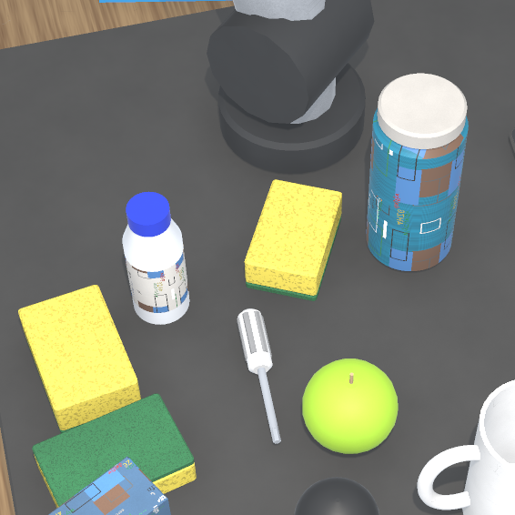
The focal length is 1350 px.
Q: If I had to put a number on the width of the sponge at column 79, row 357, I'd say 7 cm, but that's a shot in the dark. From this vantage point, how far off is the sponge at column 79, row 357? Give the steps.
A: Actual size ≈ 6.1 cm
Edge pixels: (39, 371), (120, 341)
Size in pixels = √((120 − 39)² + (371 − 341)²) = 86 px
Distance from the camera = focal length × actual size / size in pixels = 1350 × 6.1 / 86 = 95.8 cm
